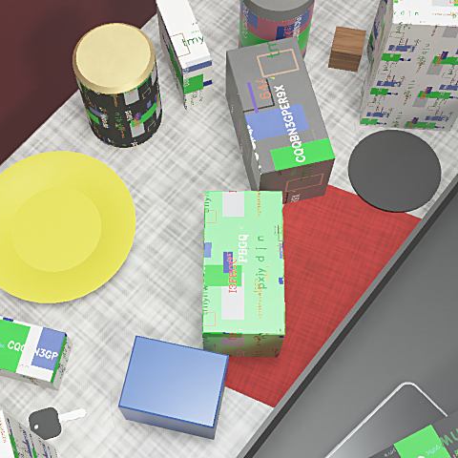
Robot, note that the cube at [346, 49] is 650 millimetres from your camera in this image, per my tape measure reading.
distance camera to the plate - 633 millimetres
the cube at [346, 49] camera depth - 650 millimetres
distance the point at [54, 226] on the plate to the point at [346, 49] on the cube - 268 millimetres
